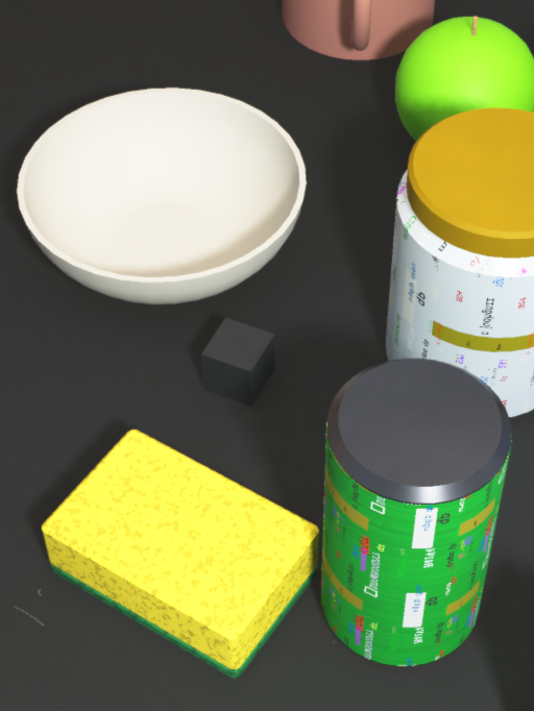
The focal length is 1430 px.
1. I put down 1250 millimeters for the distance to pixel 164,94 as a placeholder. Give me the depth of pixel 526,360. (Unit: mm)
623 millimeters
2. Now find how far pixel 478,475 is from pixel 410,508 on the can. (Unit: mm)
26 millimeters
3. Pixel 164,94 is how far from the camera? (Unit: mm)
748 millimeters
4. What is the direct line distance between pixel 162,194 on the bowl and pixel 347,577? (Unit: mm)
288 millimeters
